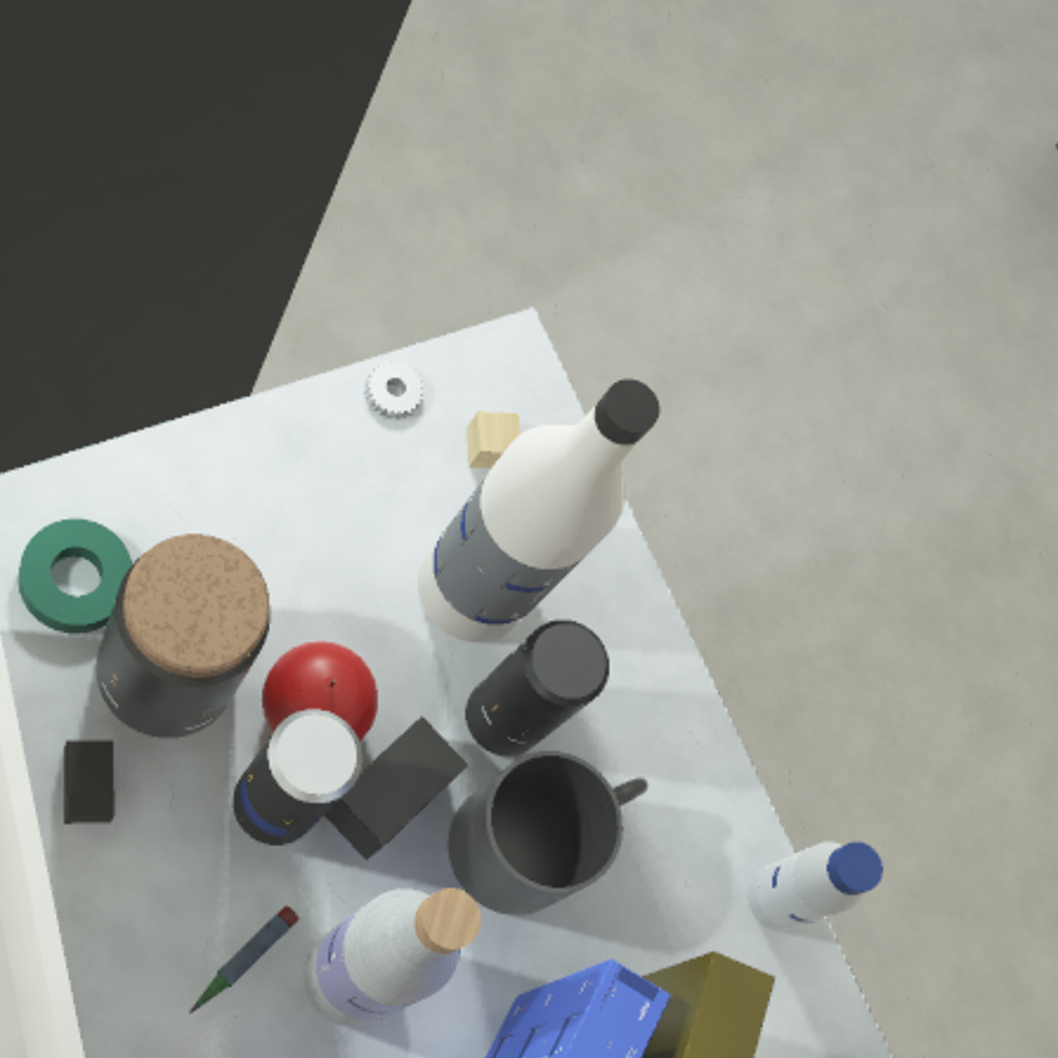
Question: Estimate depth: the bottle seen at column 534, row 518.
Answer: 105.7 centimeters.

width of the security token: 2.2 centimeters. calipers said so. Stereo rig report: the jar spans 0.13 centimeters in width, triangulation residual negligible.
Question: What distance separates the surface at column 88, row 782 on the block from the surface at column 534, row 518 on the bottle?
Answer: 31 centimeters.

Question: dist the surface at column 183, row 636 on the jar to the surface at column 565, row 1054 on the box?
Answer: 30.2 centimeters.

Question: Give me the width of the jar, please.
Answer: That 0.13 centimeters doesn't fit this picture. I'd estimate 8.4 centimeters.

